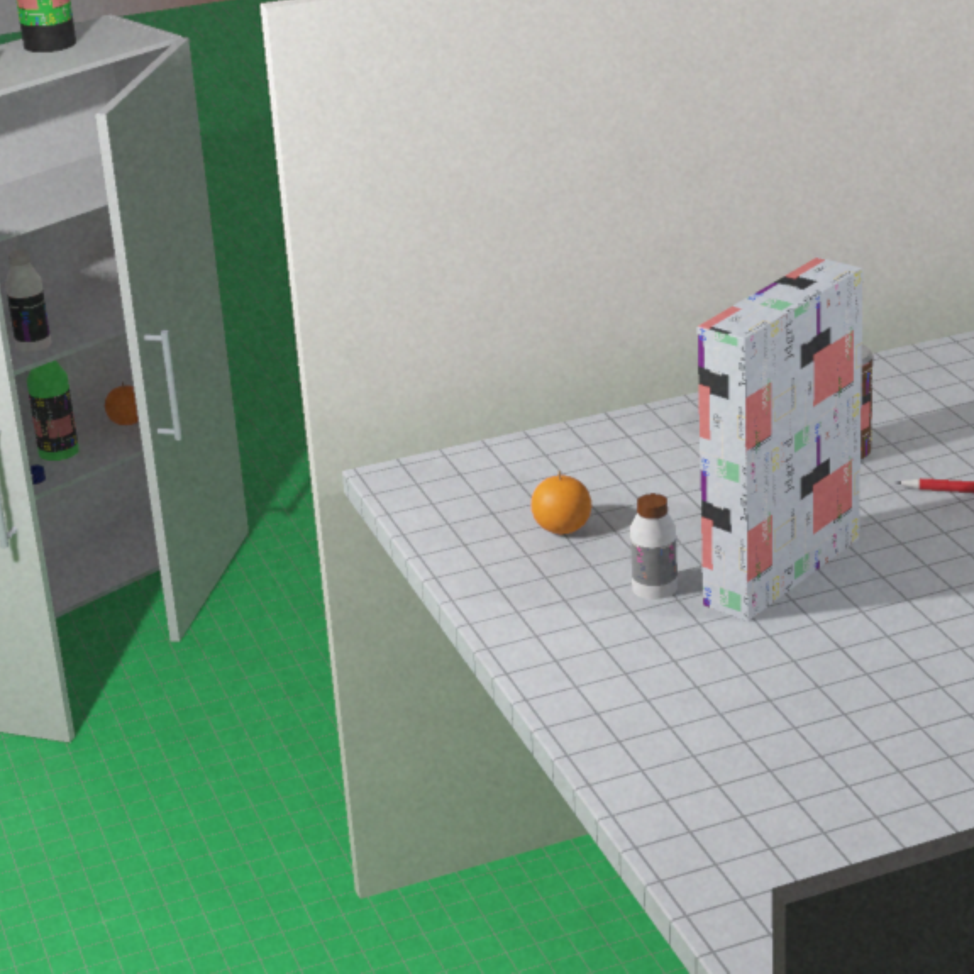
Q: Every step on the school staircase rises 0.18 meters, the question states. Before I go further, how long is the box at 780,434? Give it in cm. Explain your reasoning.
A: Depth ≈ 229.4 cm
Endpoints: (780, 278), (780, 597)
Span in pixels = 597 - 278 = 319 px
Focal length ≈ 2370 px
True span = depth · span in pixels / focal length = 229.4 · 319 / 2370 = 30.9 cm
